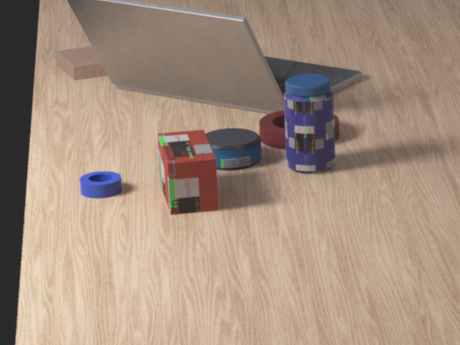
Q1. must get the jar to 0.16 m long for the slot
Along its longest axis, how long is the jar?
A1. Looks like 0.13 m.

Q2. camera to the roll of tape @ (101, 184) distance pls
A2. About 3.15 m.

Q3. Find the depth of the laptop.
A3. The camera is 3.45 m from the laptop.

